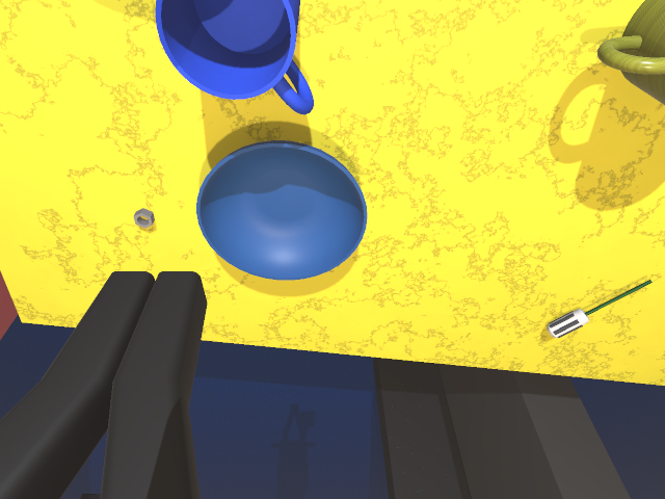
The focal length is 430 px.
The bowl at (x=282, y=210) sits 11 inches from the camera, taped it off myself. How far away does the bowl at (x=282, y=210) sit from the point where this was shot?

11 inches

